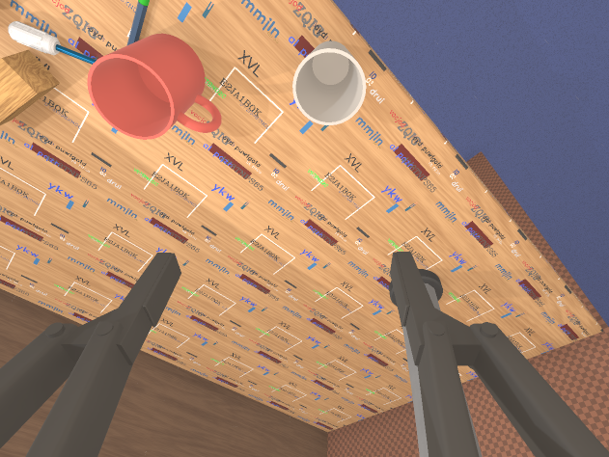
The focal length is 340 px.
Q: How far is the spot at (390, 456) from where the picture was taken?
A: About 81.6cm.
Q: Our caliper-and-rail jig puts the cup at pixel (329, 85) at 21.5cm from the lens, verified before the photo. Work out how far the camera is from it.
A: 21.5cm.
